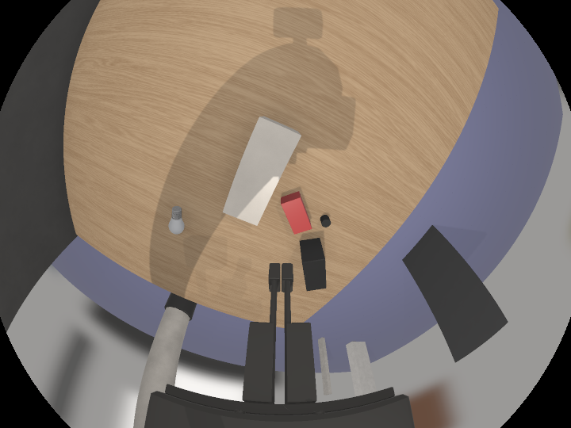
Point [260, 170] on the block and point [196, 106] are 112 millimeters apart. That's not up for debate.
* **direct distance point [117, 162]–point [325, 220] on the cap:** 319 millimeters
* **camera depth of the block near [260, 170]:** 173 millimeters
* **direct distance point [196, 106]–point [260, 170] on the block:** 112 millimeters
